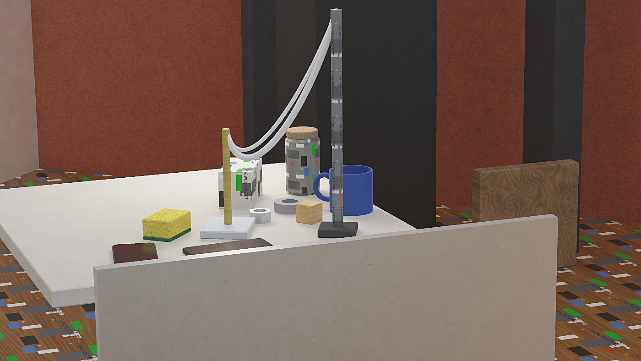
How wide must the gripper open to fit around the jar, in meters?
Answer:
around 0.07 m
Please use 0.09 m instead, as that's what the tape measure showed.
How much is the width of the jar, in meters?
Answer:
0.09 m
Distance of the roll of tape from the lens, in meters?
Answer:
around 4.02 m
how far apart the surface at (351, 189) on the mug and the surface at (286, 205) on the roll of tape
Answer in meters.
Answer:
around 0.17 m
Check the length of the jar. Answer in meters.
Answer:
around 0.18 m
